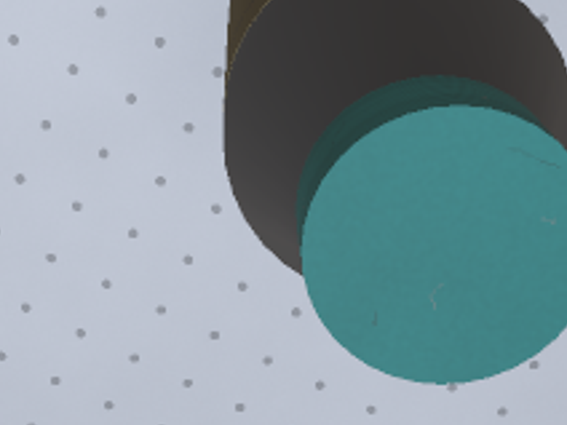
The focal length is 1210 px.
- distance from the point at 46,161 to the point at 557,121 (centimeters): 14
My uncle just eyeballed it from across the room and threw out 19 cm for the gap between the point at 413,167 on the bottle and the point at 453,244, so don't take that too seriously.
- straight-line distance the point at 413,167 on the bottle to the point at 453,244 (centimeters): 1
